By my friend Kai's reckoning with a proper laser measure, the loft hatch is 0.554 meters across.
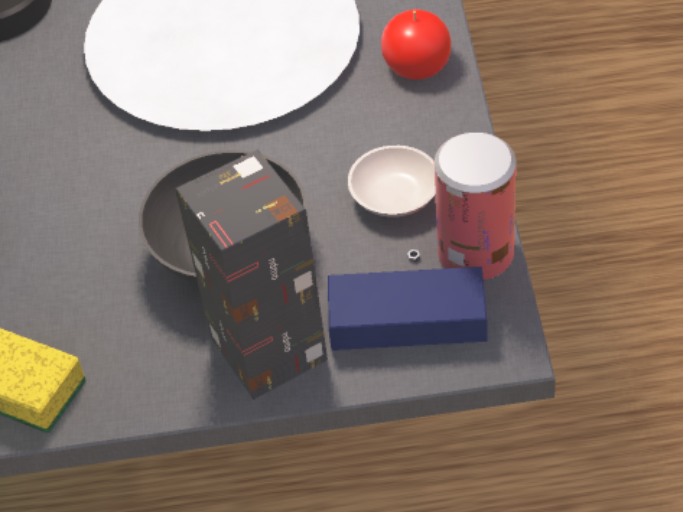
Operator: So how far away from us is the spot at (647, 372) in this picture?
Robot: 1.982 meters
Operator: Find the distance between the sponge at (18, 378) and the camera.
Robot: 1.207 meters
